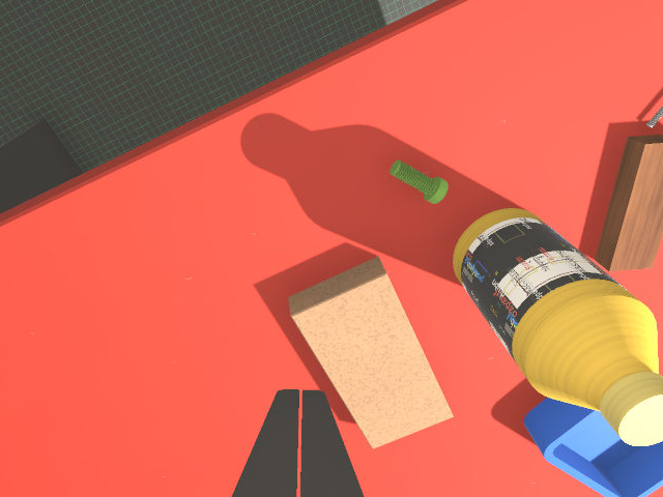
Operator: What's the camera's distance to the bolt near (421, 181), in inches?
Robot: I'd estimate 12in.
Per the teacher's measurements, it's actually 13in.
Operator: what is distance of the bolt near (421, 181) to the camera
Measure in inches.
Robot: 13in.
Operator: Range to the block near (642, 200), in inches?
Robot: The camera is 14in from the block near (642, 200).
